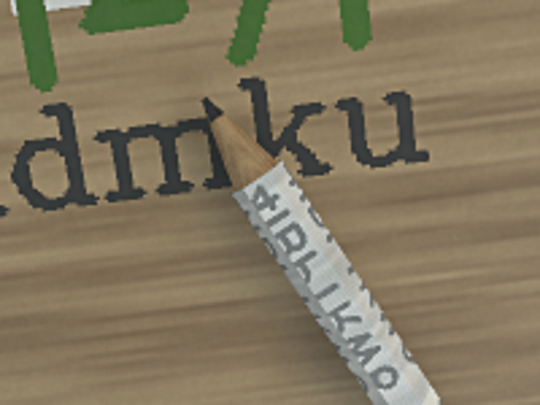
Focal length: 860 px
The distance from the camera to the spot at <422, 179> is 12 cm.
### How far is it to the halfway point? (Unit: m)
It works out to 0.06 m.

